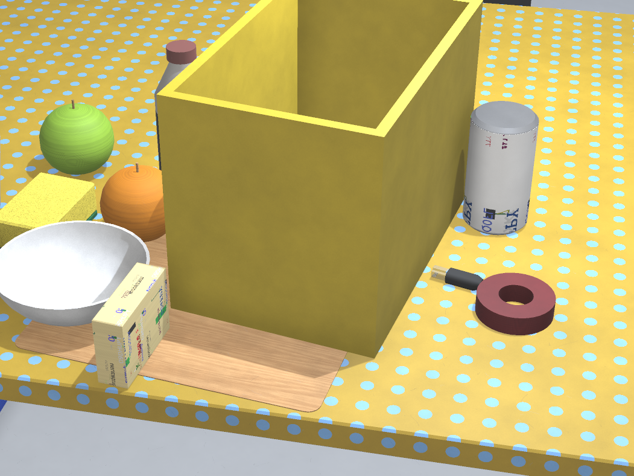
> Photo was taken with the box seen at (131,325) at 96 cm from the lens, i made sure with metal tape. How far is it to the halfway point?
48 cm
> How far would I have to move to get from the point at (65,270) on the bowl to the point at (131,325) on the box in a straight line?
16.5 cm
